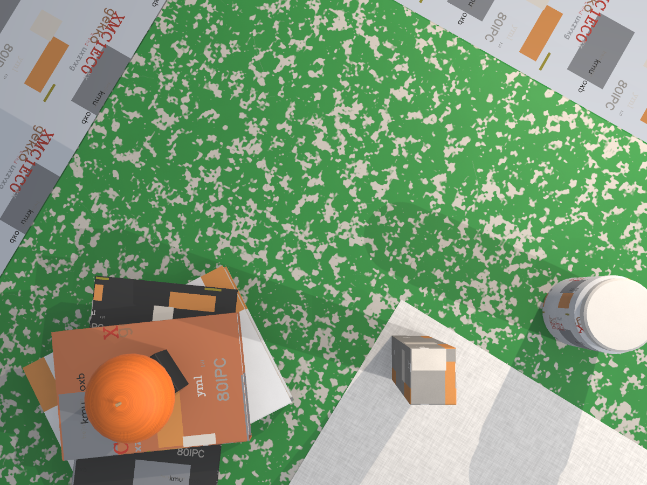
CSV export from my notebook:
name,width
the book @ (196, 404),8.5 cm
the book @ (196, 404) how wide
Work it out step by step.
Physical size ≈ 8.5 cm (from the question)
So the width is 8.5 cm.
